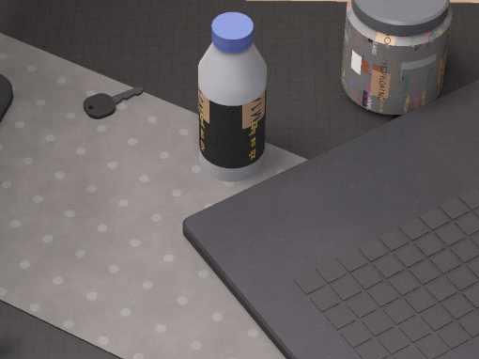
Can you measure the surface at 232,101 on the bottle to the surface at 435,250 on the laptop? Straight line: 18.5 centimeters.
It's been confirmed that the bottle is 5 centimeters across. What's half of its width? Going by the figure you gave, it's 2.5 centimeters.
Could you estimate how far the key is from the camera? It's 126 centimeters away.
